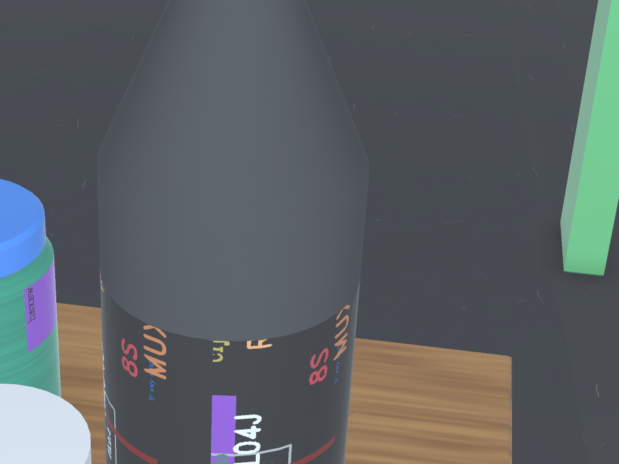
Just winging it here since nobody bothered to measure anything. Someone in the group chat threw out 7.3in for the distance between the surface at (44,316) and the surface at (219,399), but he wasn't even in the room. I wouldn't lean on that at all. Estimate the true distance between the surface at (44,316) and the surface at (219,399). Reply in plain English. About 6.4in apart.
